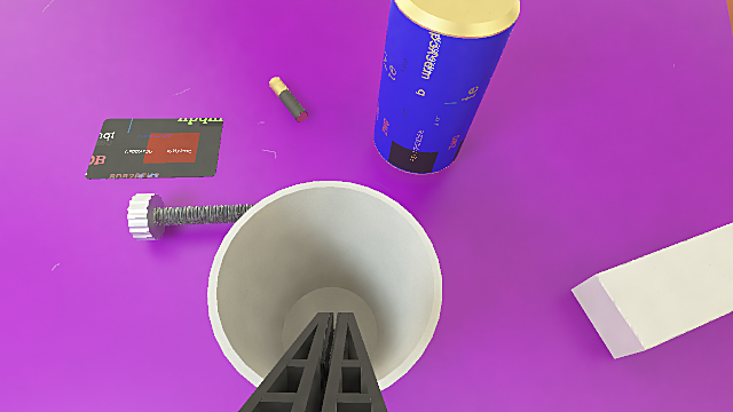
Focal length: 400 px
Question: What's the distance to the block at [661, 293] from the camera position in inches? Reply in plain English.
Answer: The scene depth at the block at [661, 293] is 8.8 inches.

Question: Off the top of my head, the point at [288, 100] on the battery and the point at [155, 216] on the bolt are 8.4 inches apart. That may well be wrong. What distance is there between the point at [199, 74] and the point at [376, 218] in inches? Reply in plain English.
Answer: Going straight from the point at [199, 74] to the point at [376, 218] covers 9.3 inches.

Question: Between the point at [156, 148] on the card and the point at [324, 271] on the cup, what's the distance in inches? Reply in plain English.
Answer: As the crow flies, the point at [156, 148] on the card to the point at [324, 271] on the cup is 6.4 inches.

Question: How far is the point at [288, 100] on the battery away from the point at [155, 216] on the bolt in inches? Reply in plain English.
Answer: A straight line from the point at [288, 100] on the battery to the point at [155, 216] on the bolt would be 5.1 inches long.

